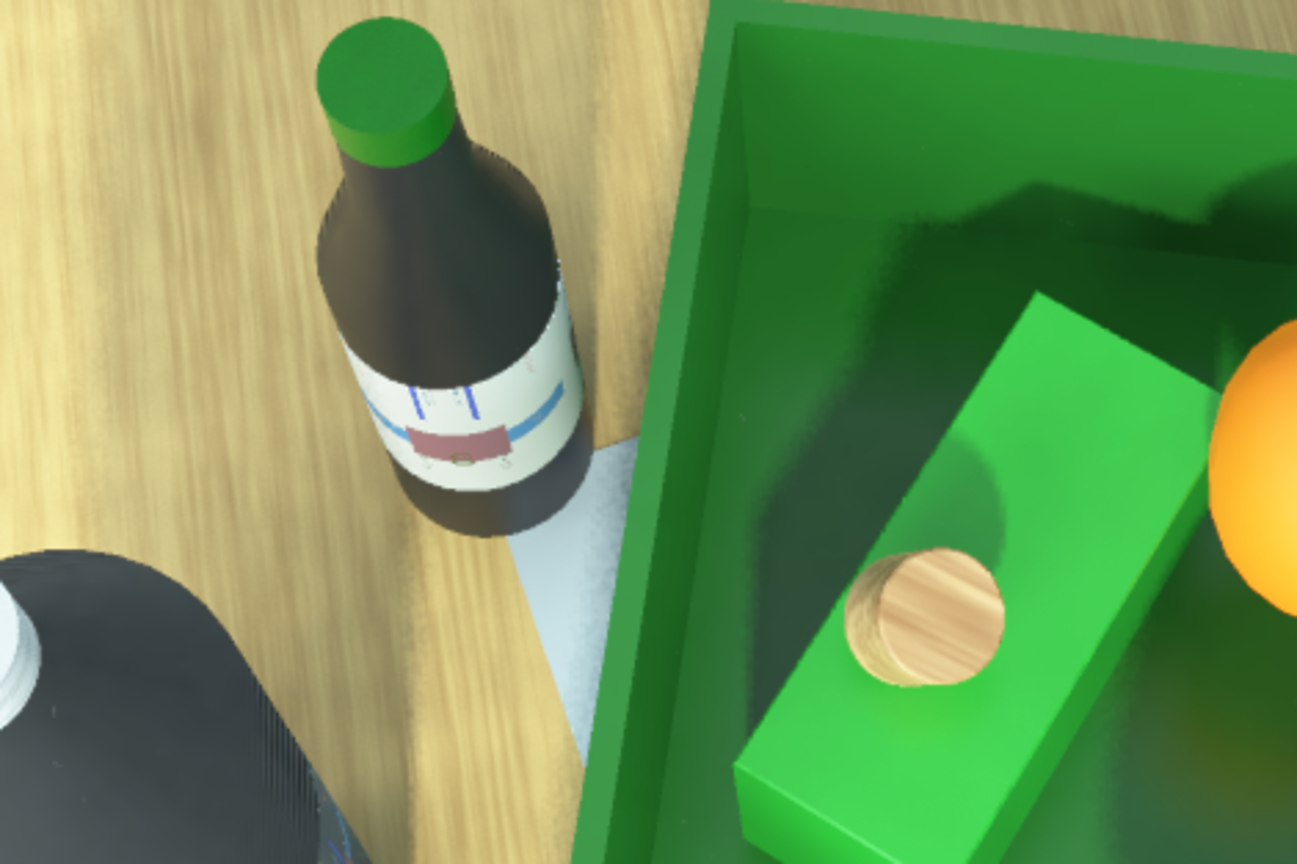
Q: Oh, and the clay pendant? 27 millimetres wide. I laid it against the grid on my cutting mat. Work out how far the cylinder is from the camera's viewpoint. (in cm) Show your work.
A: Physical size ≈ 3.9 cm
Edge pixels: (845, 616), (1003, 616)
Size in pixels = 1003 - 845 = 158 px
Focal length ≈ 2990 px
Distance from the camera = focal length · physical size / size in pixels = 2990 · 3.9 / 158 = 73.8 cm
